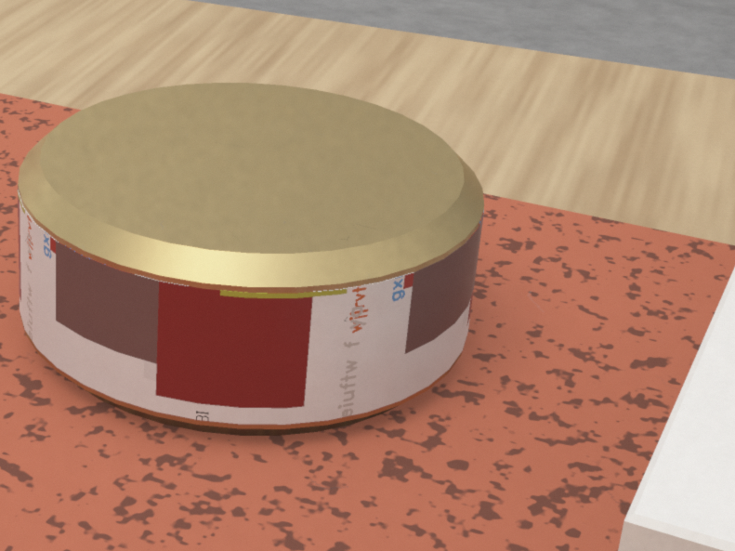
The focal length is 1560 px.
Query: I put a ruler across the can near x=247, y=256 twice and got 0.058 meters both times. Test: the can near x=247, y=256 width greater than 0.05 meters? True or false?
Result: True.
